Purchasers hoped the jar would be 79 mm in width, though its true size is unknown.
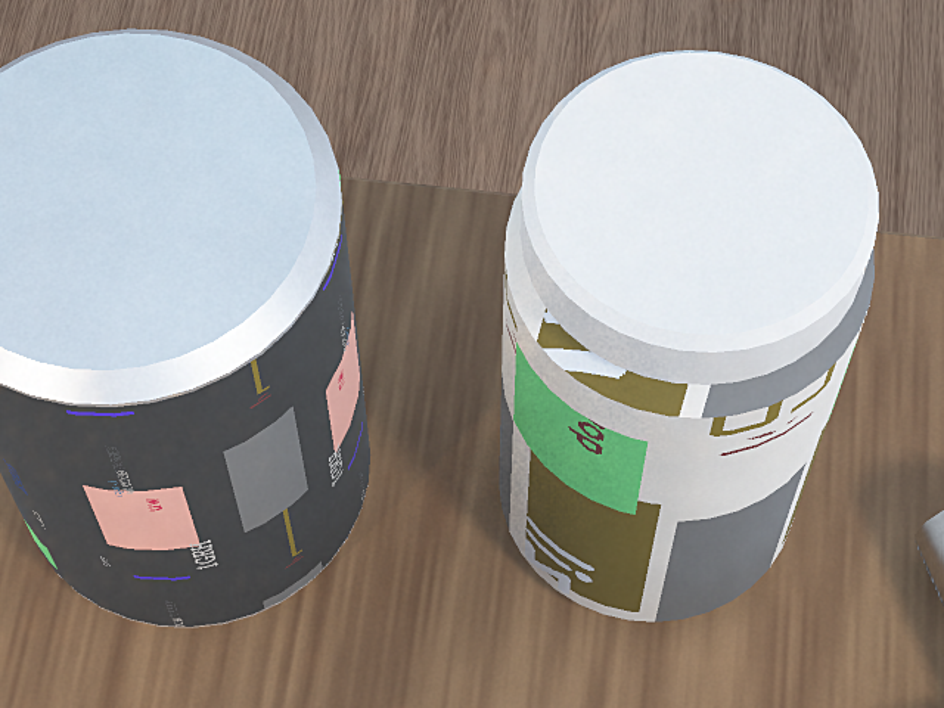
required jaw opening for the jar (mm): 59
